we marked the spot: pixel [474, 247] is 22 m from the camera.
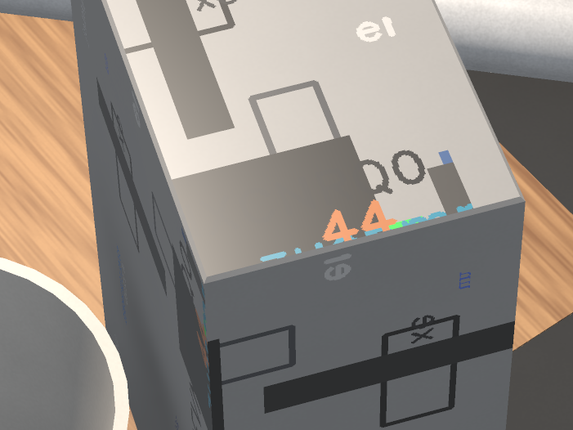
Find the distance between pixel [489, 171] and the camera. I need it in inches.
21.8 inches
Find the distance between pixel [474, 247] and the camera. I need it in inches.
Roughly 22 inches. The 22 m figure must have the wrong number or unit.
